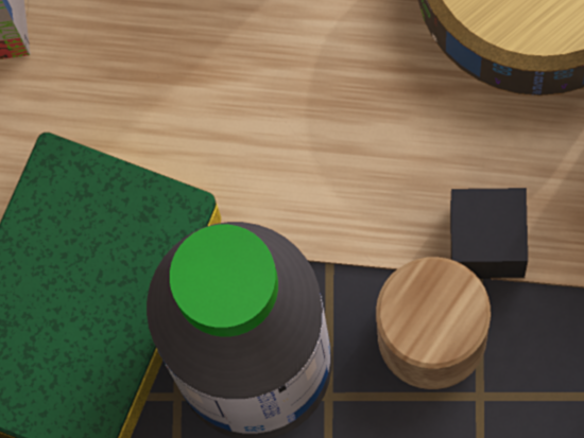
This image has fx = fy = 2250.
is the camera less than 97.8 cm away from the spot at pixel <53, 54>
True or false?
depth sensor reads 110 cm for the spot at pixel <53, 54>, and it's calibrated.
False
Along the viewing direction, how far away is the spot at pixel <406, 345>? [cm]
Approximately 100.1 cm
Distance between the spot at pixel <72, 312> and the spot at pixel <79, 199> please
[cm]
Approximately 5.3 cm
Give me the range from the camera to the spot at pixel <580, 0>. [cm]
Approximately 104.1 cm
